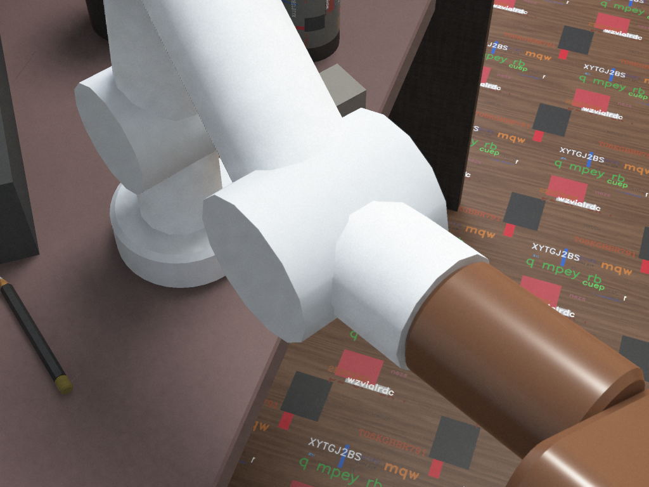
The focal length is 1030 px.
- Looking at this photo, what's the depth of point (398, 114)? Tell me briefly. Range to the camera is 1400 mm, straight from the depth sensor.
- The depth of point (398, 114) is 1400 mm.
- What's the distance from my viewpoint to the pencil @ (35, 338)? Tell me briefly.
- The pencil @ (35, 338) sits 643 mm from the camera.
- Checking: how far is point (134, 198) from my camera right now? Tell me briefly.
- Point (134, 198) has a depth from the camera of 677 mm.
